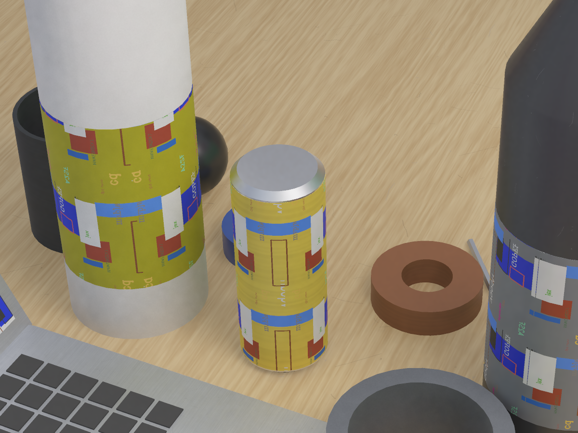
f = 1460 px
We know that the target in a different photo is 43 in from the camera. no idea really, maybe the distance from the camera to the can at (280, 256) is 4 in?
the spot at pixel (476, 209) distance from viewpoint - 39 in
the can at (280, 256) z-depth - 32 in
